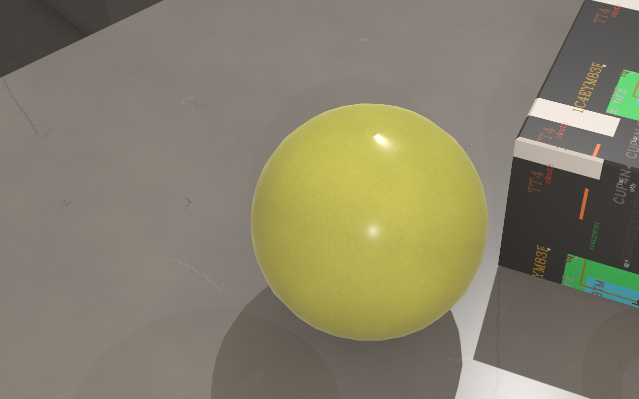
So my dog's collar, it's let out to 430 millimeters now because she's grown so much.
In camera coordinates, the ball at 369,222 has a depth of 291 millimeters.
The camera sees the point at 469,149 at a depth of 396 millimeters.
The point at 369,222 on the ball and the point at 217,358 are 71 millimeters apart.
